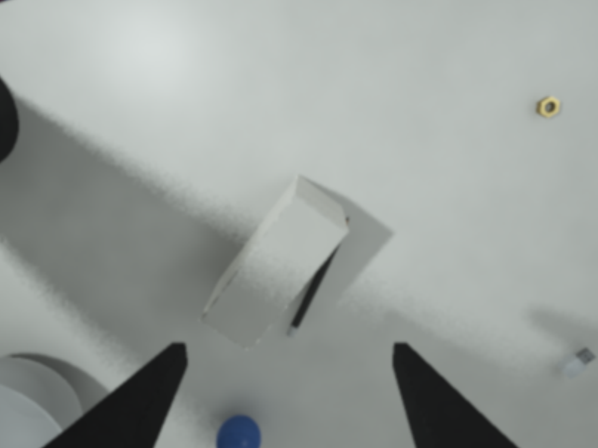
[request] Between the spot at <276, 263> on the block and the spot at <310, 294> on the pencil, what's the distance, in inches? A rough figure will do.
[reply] Approximately 3 in
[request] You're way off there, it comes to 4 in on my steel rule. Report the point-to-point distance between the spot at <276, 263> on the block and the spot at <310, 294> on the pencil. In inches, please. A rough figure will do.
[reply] 4 in
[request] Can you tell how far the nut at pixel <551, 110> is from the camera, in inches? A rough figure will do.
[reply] Approximately 13 in
